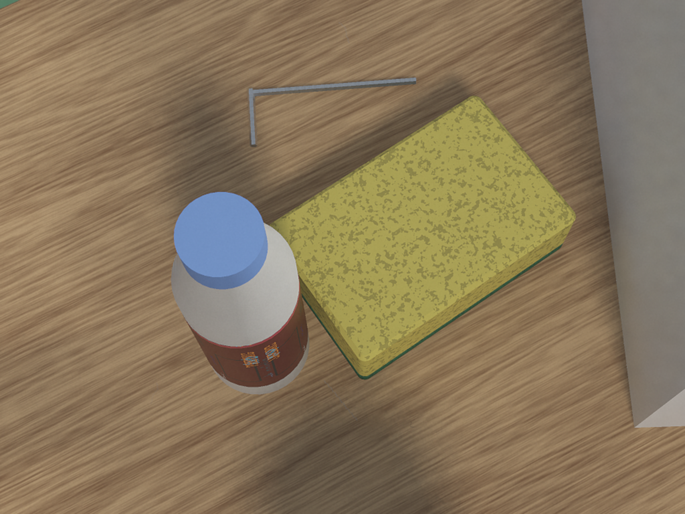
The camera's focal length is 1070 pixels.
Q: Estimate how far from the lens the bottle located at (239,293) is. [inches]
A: ~14.4 in
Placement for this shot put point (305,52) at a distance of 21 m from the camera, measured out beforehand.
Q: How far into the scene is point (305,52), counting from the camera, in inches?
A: About 21 in, going by the photo. Is 21 m a typo?
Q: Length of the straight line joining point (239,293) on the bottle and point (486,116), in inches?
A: ~6.6 in
